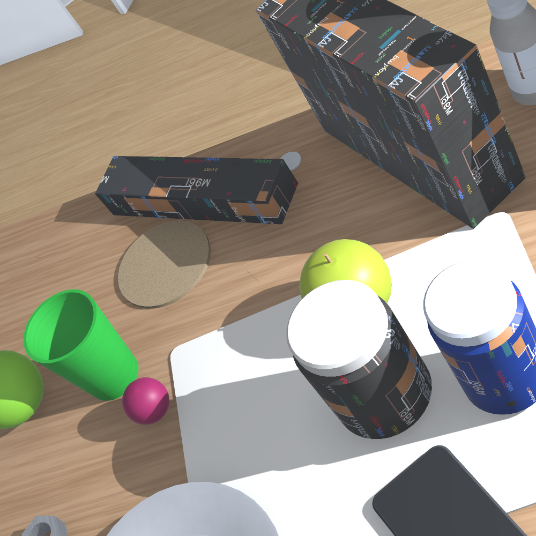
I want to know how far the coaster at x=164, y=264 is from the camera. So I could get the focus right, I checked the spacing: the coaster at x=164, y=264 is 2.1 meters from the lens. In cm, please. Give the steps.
Distance = 210.0 cm (your figure)
There's nothing to calculate: the depth is 210.0 cm.
